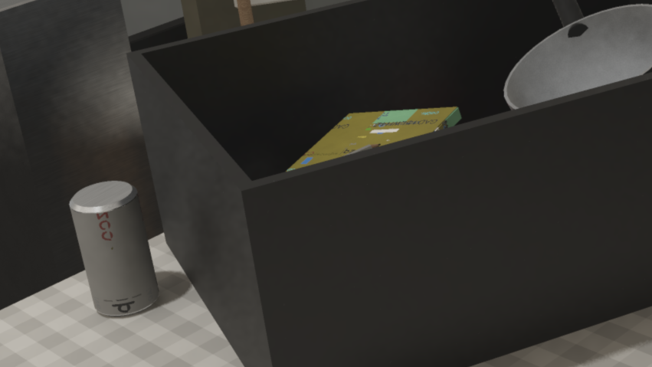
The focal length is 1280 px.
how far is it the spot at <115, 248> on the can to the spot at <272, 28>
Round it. 29 cm.
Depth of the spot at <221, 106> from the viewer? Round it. 137 cm.
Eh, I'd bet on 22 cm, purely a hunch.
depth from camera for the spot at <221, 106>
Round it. 137 cm.
